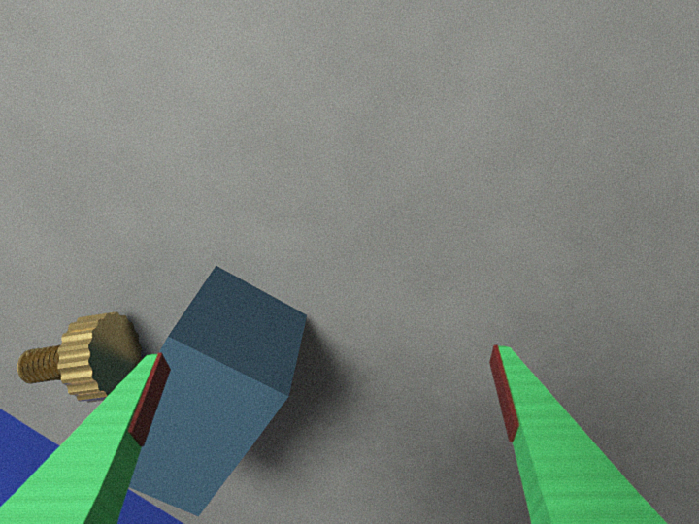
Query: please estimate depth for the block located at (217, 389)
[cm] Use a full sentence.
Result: Along the camera's viewing axis, the block located at (217, 389) is 21 centimeters out.
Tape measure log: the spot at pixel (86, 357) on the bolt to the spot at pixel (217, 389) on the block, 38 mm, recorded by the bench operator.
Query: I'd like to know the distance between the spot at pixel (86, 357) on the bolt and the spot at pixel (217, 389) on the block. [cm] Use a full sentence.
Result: From the spot at pixel (86, 357) on the bolt to the spot at pixel (217, 389) on the block it is 3.8 centimeters.
